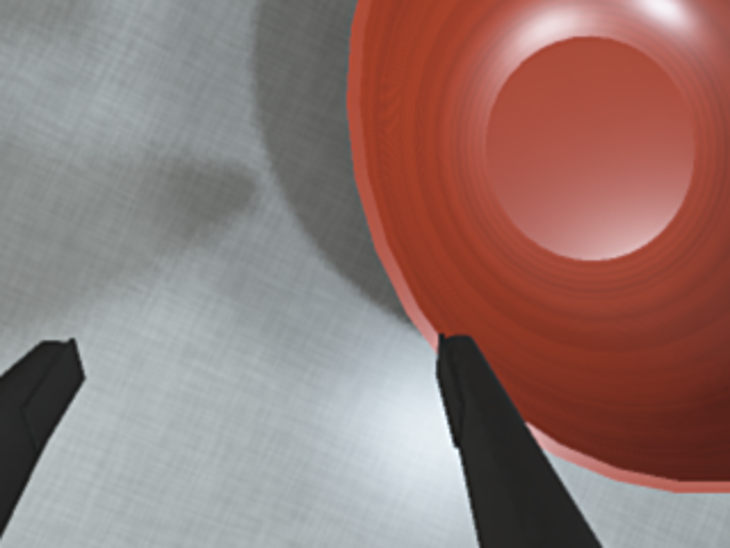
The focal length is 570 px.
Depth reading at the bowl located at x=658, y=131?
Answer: 212 mm
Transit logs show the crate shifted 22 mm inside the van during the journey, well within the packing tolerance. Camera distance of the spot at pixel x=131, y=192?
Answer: 185 mm
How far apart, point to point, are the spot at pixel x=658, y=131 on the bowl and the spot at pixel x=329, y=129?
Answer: 120 mm
